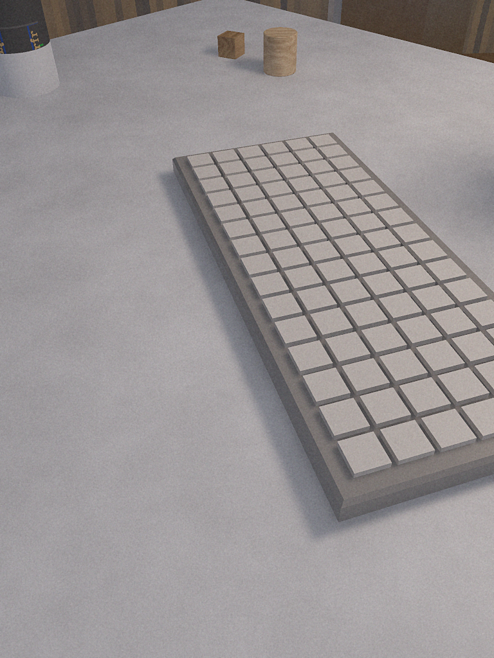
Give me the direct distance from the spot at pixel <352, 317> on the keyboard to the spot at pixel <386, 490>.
About 9.5cm.
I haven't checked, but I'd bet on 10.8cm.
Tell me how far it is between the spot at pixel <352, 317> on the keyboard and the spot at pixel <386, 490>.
About 9.5cm.
